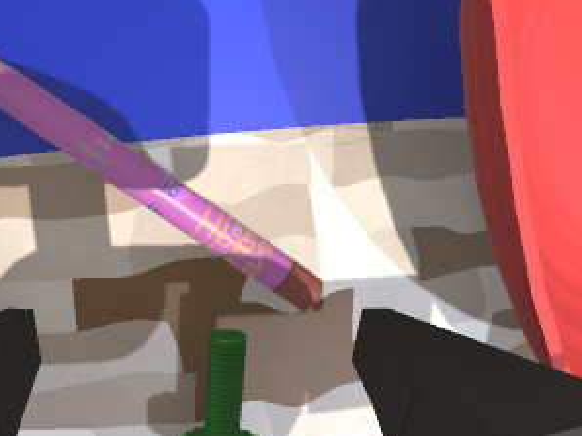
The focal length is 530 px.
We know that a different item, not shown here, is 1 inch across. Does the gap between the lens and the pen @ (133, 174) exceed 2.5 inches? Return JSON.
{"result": true}
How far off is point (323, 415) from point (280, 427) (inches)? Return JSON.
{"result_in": 0.4}
